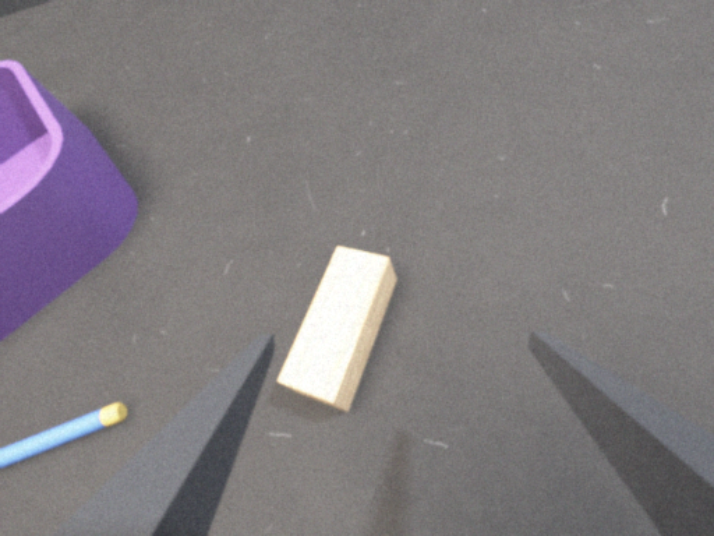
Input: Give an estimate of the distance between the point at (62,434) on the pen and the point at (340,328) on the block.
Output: 15.8 cm
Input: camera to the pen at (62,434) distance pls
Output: 20.6 cm
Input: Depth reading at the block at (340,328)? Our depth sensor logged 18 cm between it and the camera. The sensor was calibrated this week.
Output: 18 cm
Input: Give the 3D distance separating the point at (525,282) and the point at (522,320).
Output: 2 cm
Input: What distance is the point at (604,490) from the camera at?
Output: 15 cm
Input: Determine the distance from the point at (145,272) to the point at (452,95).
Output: 23.2 cm
